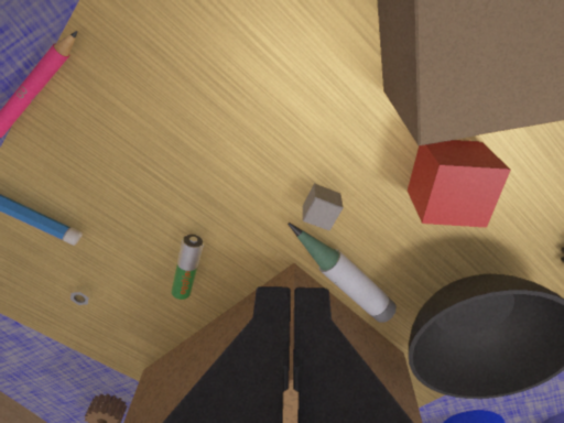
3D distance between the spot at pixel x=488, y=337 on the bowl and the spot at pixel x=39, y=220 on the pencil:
32.8 cm.
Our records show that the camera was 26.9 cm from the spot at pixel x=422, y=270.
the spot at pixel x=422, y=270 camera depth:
26.9 cm.
